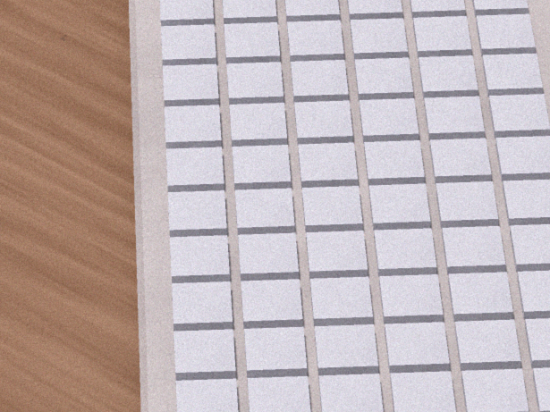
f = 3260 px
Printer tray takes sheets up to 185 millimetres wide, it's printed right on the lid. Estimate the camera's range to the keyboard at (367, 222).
roughly 916 millimetres
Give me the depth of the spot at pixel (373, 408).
roughly 857 millimetres
